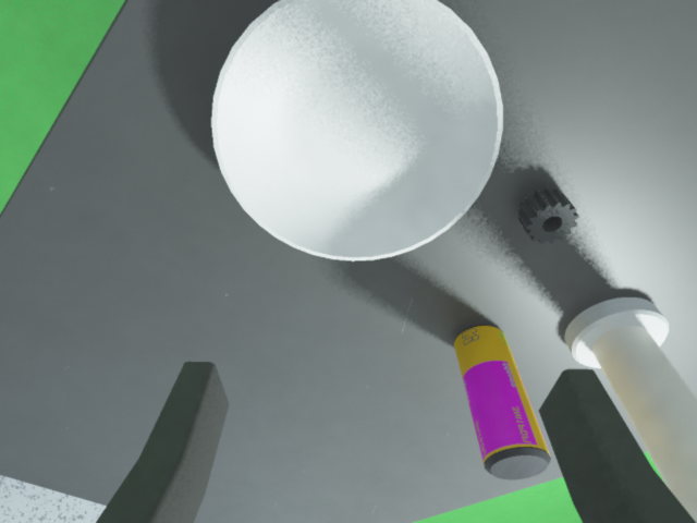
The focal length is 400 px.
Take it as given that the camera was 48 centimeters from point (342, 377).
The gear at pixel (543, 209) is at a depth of 30.3 centimeters.
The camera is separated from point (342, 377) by 48 centimeters.
